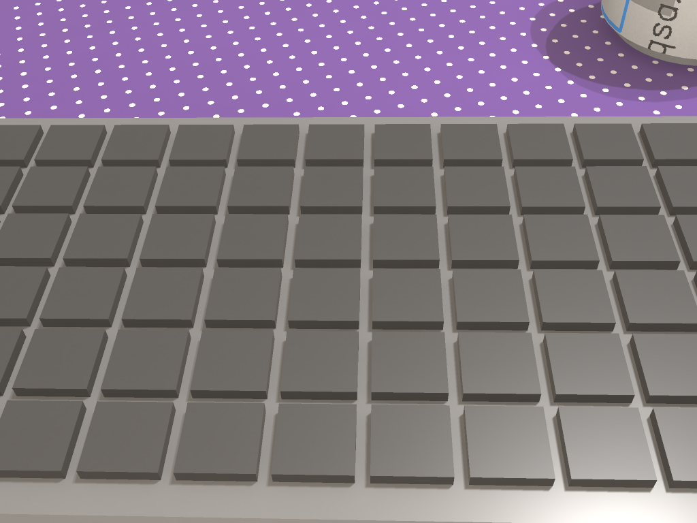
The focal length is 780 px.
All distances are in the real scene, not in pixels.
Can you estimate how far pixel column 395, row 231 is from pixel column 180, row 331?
58 millimetres
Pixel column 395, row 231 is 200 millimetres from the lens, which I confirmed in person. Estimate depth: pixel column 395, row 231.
200 millimetres
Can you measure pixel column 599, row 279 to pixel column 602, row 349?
21 millimetres
